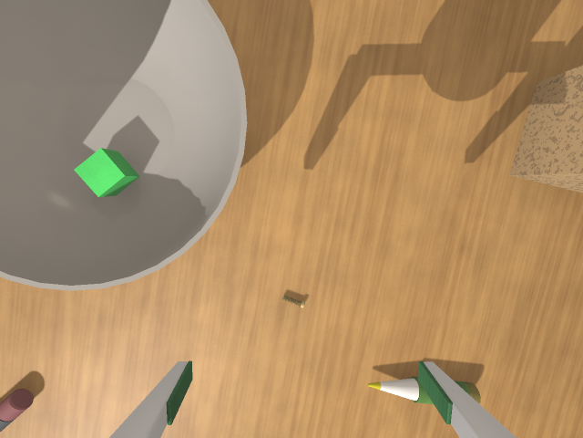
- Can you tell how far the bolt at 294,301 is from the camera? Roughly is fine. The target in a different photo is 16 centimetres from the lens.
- approximately 24 centimetres
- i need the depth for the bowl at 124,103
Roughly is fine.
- approximately 21 centimetres
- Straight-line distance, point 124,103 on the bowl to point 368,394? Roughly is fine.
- approximately 30 centimetres
